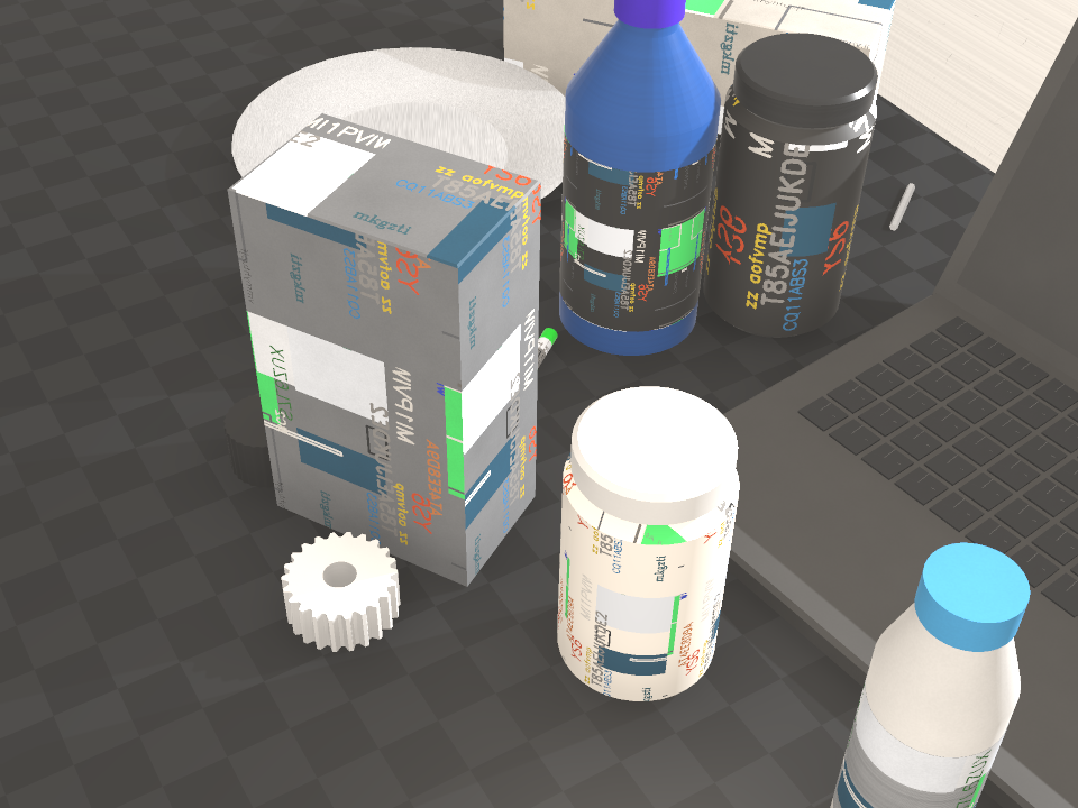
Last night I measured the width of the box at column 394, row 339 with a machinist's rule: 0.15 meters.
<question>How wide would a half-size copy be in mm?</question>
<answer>75 millimetres.</answer>
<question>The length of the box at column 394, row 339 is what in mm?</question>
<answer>229 millimetres.</answer>
